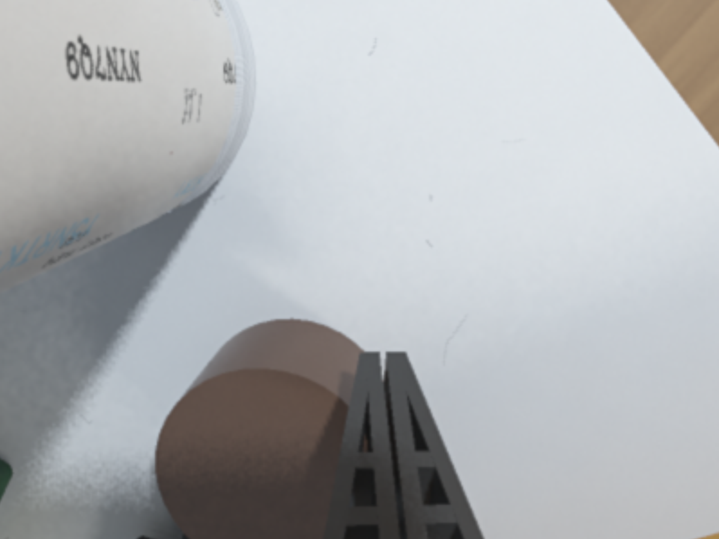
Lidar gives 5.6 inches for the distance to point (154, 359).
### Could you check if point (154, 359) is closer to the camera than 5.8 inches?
Yes

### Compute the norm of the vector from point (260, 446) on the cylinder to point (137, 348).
1.7 inches

